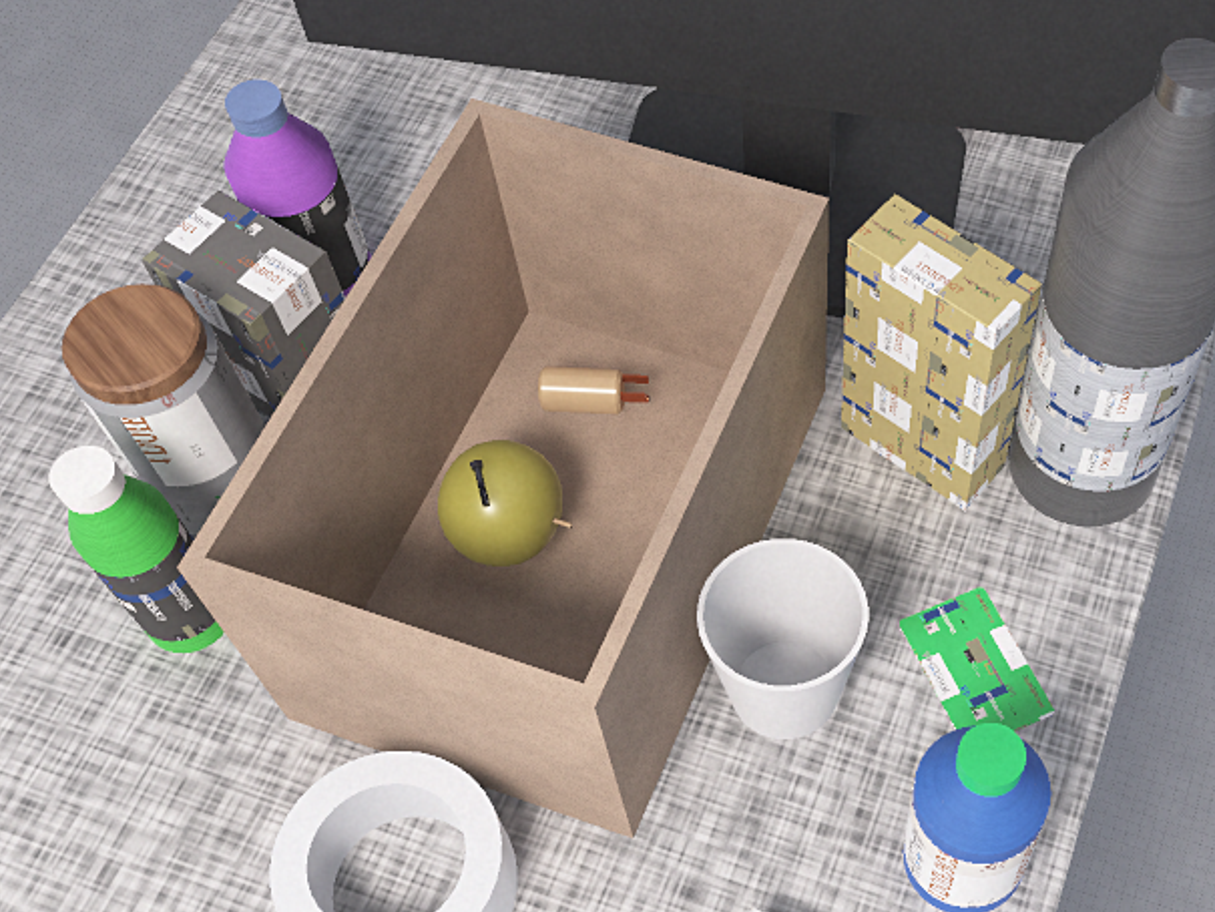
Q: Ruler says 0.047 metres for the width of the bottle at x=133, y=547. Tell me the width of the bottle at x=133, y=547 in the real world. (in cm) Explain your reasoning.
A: Physical size = 4.7 cm (as stated)
So the width is 4.7 cm.
